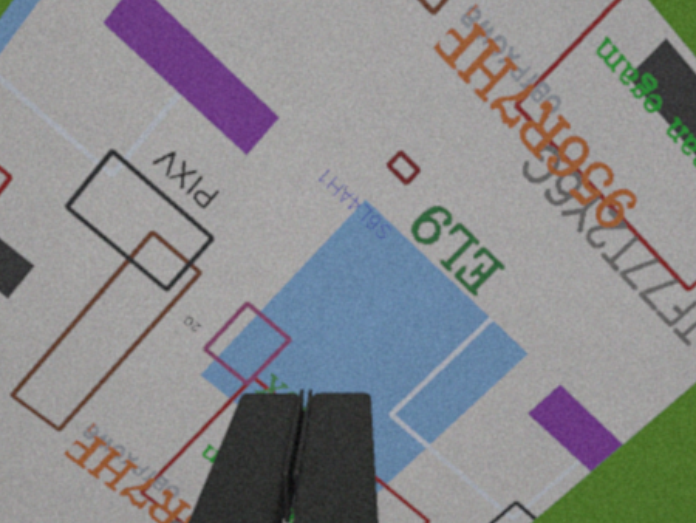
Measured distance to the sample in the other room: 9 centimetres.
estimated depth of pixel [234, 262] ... 15 centimetres
